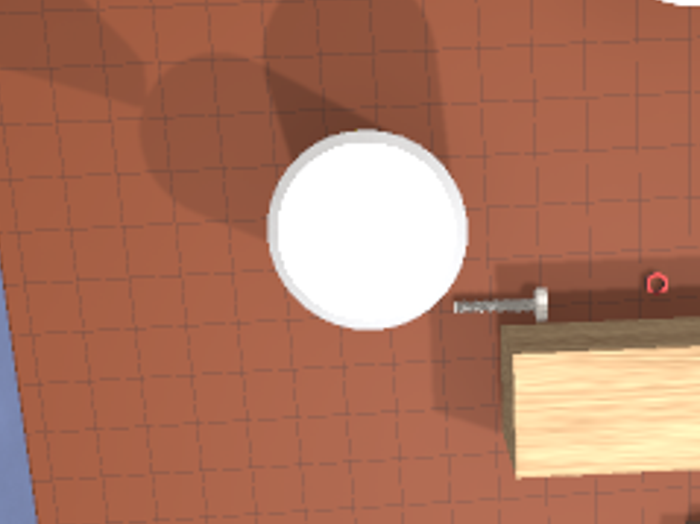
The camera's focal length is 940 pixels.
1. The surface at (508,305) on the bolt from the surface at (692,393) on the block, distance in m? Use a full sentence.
Between the surface at (508,305) on the bolt and the surface at (692,393) on the block, the distance is 0.094 meters.
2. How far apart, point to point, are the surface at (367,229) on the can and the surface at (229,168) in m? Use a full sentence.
Measured in 3D, the distance from the surface at (367,229) on the can to the surface at (229,168) is 0.141 meters.
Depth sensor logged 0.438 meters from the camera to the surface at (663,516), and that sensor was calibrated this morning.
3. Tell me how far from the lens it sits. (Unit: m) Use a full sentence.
The surface at (663,516) is at a depth of 0.438 meters.
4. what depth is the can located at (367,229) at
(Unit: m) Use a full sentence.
Seen from the camera, the can located at (367,229) lies at a depth of 0.31 meters.
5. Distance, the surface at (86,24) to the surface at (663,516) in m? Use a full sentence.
As the crow flies, the surface at (86,24) to the surface at (663,516) is 0.348 meters.
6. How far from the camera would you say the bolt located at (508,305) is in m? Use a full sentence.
Measured from the camera, the bolt located at (508,305) is 0.423 meters away.
